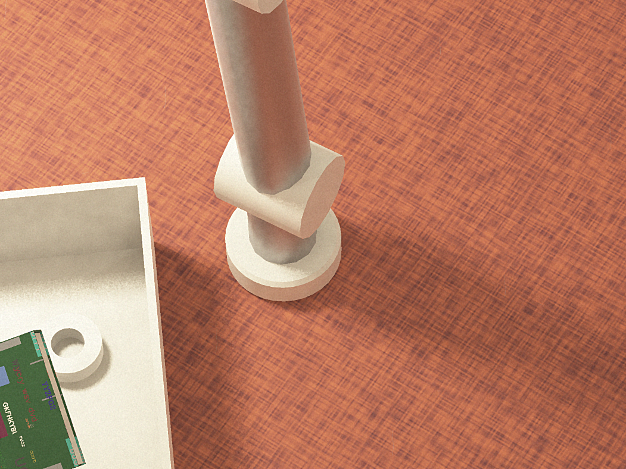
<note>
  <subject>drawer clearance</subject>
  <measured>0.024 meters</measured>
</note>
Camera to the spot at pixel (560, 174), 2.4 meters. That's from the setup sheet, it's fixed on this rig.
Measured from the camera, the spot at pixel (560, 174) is 2.4 meters away.
